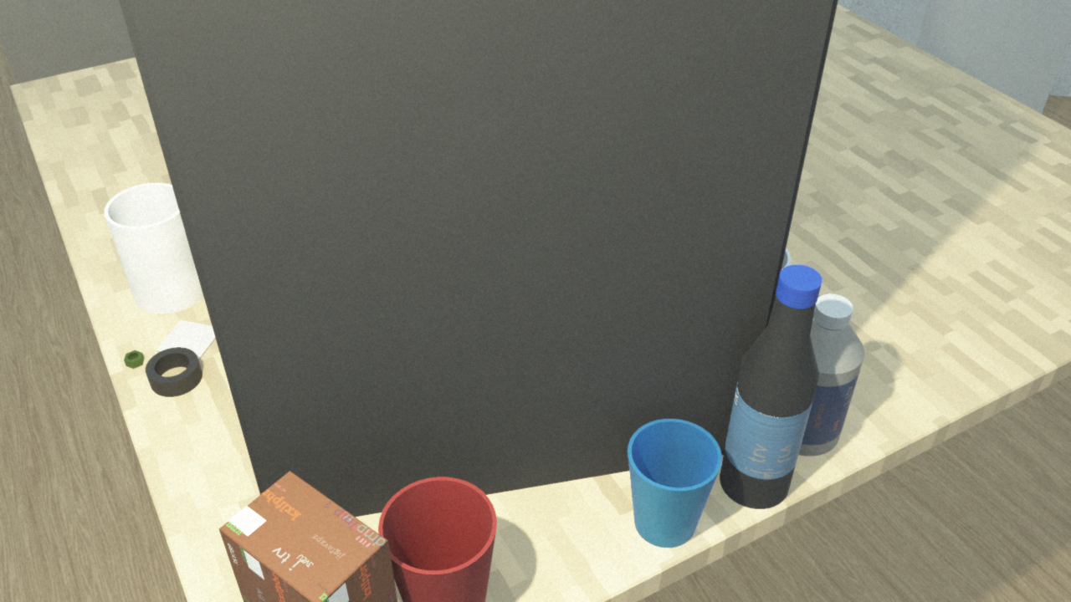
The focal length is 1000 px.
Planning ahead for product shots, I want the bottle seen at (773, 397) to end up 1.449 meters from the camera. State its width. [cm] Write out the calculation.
Distance ≈ 76.9 cm
Edge pixels: (738, 378), (814, 394)
Size in pixels = √((814 − 738)² + (394 − 378)²) = 78 px
Physical size = distance × size in pixels ÷ focal length = 76.9 × 78 ÷ 1000 = 6.0 cm
